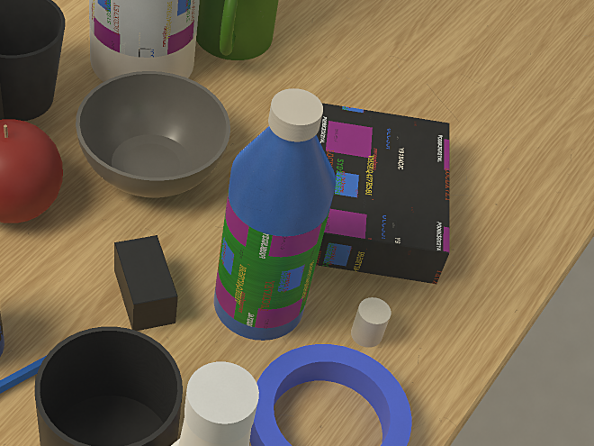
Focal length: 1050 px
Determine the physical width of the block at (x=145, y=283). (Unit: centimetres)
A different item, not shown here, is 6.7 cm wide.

3.5

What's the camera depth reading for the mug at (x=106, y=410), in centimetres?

68.3

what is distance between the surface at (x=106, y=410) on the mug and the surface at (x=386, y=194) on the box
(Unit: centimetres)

26.3

